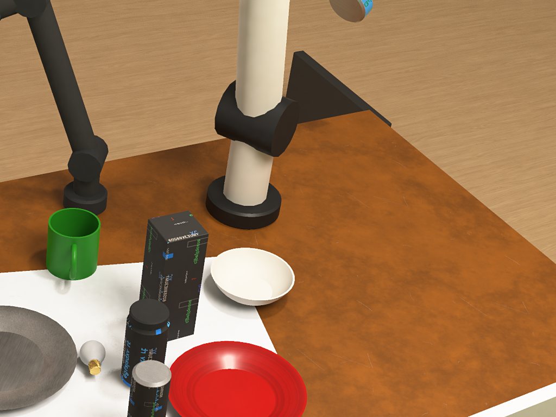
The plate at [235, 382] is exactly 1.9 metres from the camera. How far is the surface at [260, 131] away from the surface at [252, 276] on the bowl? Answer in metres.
around 0.27 metres
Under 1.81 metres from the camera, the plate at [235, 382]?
no
